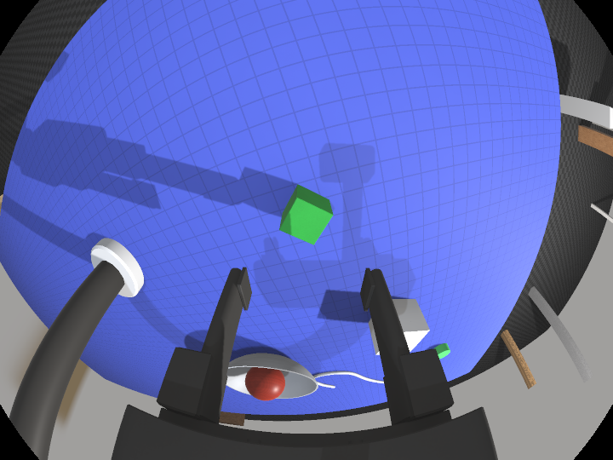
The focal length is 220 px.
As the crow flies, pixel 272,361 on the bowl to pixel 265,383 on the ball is 5.2 centimetres.
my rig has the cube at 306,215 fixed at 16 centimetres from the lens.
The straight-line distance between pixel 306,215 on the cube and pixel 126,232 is 22 centimetres.
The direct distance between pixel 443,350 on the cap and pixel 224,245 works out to 42.8 centimetres.
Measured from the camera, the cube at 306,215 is 16 centimetres away.
